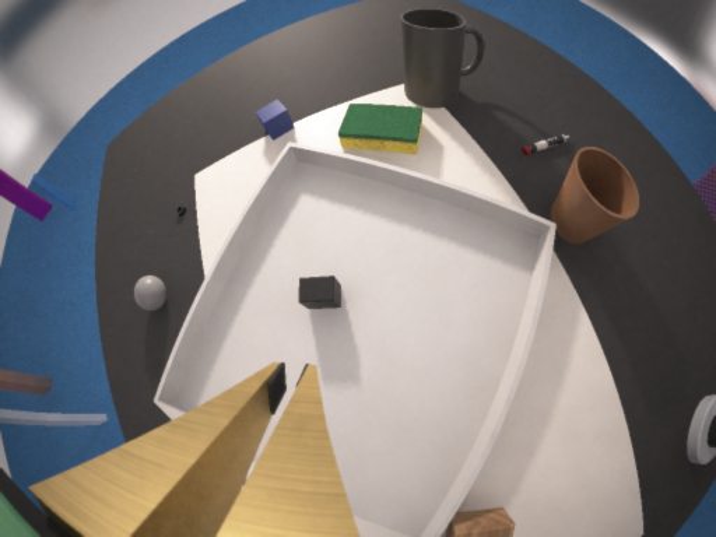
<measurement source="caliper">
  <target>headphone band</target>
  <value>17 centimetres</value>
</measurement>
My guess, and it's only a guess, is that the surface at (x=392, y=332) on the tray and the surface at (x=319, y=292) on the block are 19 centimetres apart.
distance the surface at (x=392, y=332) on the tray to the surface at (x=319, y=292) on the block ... 6.8 centimetres
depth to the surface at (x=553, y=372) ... 19.9 centimetres
